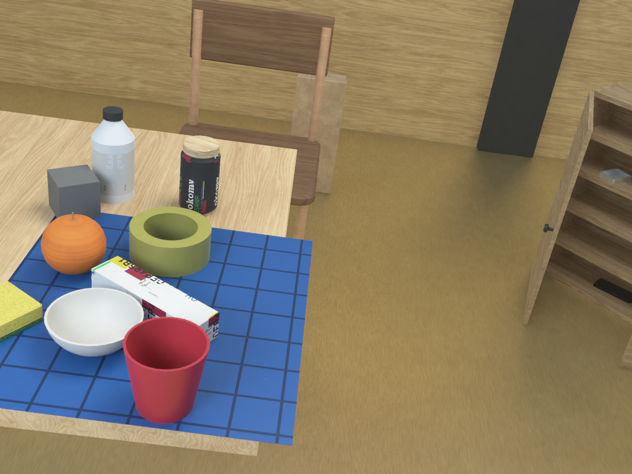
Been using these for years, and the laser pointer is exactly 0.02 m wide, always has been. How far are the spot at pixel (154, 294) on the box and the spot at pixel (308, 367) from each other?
Around 1.267 m.
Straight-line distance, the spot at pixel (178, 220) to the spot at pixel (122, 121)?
Around 0.189 m.
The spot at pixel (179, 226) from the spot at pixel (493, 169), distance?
Around 2.655 m.
